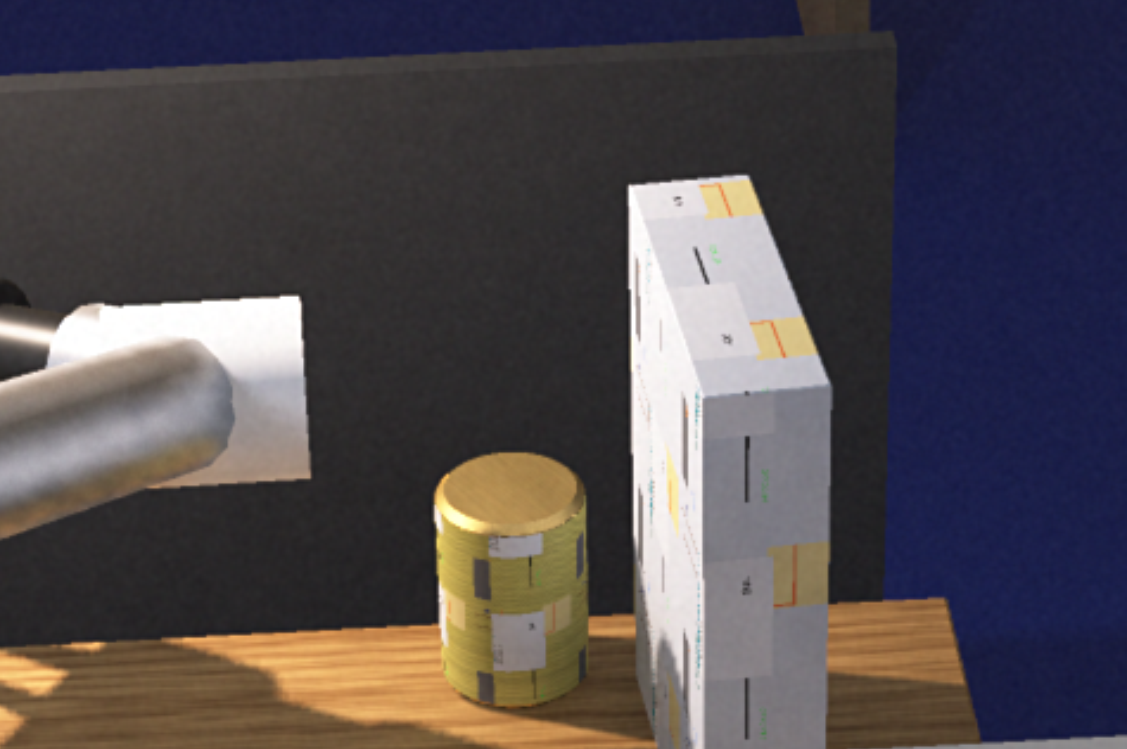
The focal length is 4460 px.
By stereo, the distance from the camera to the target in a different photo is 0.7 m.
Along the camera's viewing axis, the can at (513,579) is 2.18 m out.
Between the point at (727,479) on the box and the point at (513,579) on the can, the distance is 0.24 m.
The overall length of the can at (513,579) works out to 0.13 m.
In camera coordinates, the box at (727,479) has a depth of 1.96 m.
